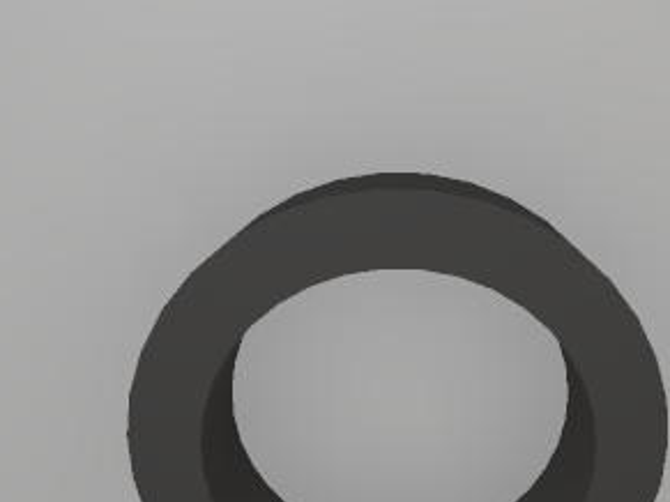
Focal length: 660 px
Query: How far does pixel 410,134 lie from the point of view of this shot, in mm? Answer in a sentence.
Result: The camera depth at pixel 410,134 is 133 mm.
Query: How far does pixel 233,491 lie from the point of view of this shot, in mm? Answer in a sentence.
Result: The camera is separated from pixel 233,491 by 139 mm.
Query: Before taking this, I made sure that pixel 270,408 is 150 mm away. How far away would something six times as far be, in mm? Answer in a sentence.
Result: That would be 900 mm.
